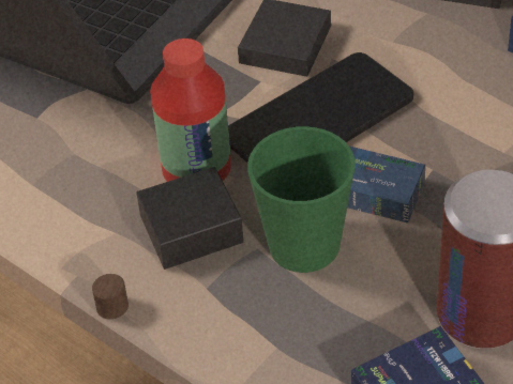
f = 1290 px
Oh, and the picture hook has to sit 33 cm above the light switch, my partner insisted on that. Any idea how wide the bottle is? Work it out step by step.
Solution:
Depth ≈ 97.5 cm
Opposite edges: (154, 114), (226, 107)
Size in pixels = √((226 - 154)² + (114 - 107)²) = 72 px
Real size = depth · size in pixels / focal length = 97.5 · 72 / 1290 = 5.4 cm
